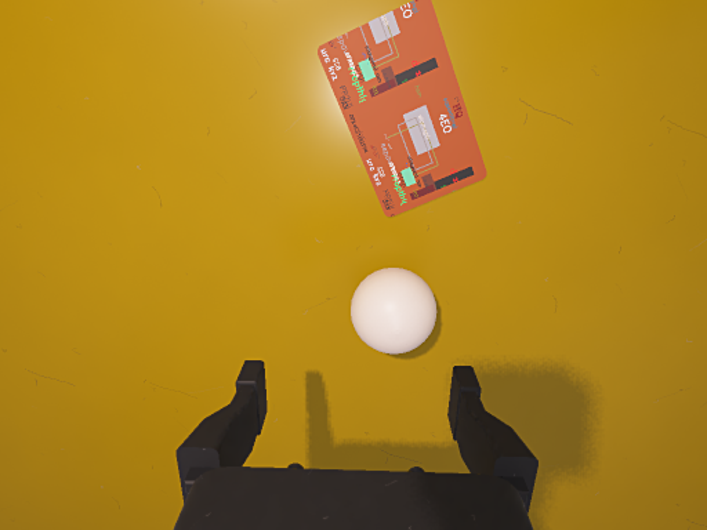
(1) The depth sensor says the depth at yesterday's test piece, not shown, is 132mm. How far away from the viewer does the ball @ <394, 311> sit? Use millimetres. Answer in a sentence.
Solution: I'd say 210mm.
